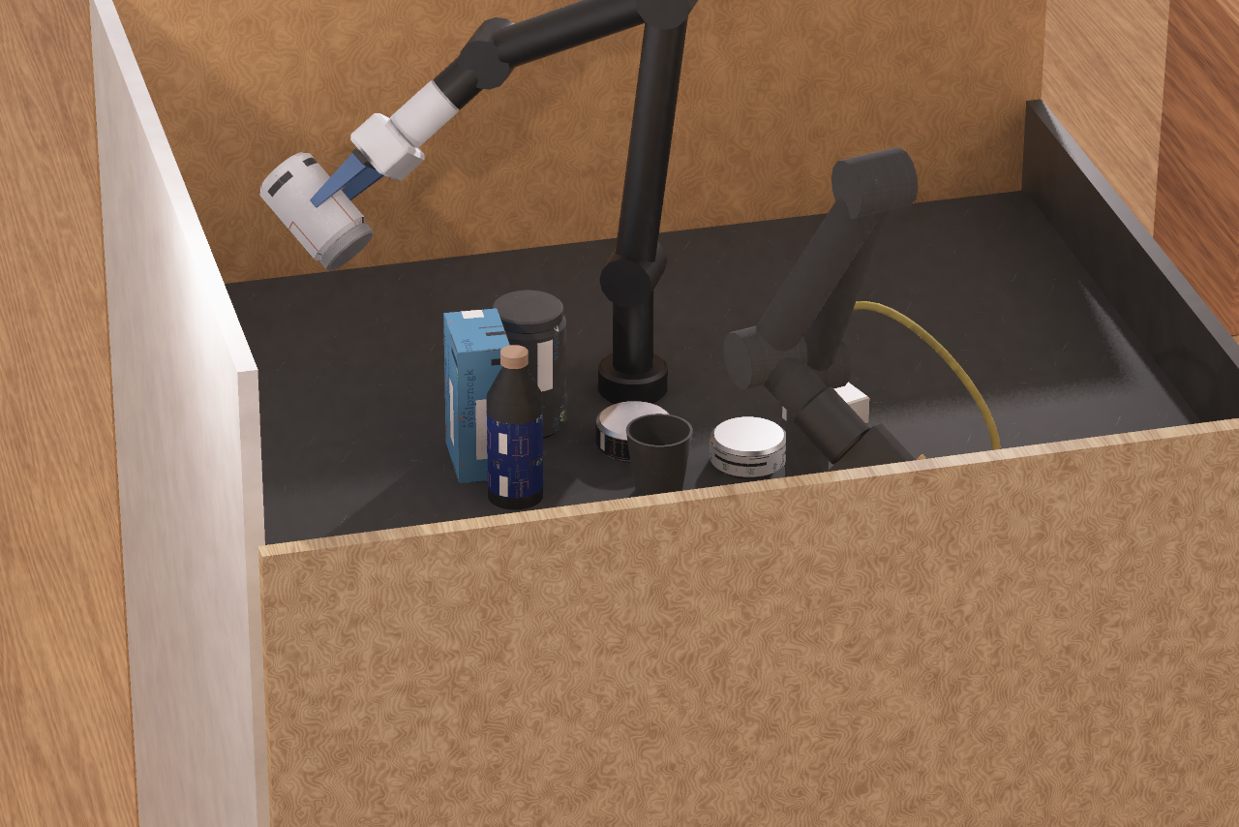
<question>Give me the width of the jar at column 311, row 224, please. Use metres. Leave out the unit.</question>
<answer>0.07</answer>
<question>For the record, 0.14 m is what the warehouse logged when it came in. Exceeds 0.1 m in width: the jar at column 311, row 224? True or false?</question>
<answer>true</answer>
